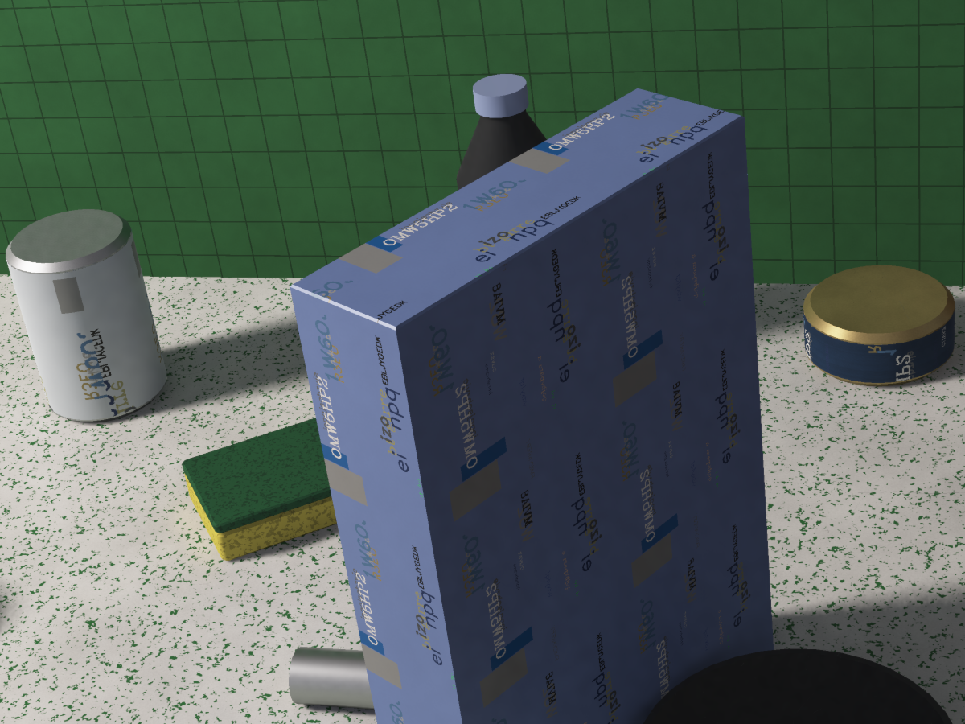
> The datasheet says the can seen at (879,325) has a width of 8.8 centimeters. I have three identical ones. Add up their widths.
26.4 centimeters
